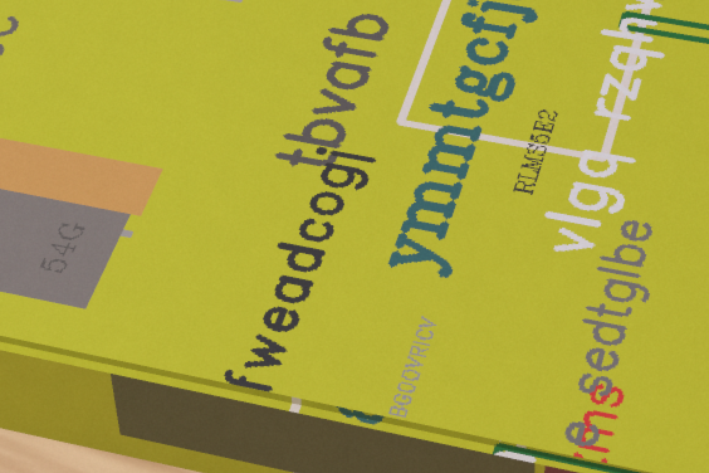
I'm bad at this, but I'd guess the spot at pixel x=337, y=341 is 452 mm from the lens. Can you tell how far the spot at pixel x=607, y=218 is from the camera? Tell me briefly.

Depth: 228 mm.

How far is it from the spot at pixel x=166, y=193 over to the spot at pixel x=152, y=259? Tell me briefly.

About 9 mm apart.

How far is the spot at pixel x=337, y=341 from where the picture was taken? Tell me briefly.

Looks like 218 mm.

